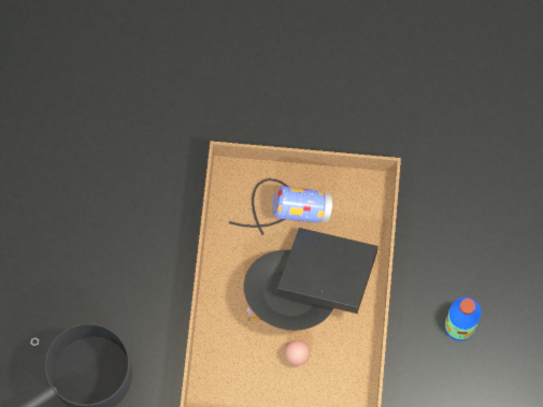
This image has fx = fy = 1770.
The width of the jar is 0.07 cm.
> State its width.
About 0.07 meters, going by the photo. Is 0.07 cm a typo?
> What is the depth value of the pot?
3.64 meters
